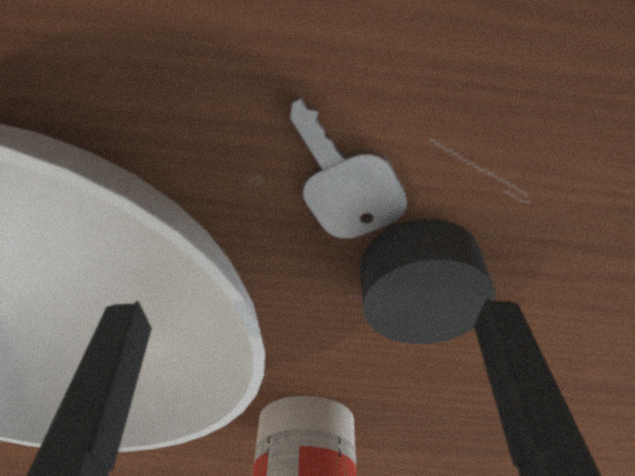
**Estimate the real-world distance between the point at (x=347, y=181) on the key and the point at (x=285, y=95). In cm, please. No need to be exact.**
3cm

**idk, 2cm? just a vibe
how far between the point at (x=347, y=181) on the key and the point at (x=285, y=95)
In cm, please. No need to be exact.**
3cm

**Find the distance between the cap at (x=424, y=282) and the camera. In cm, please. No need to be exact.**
12cm

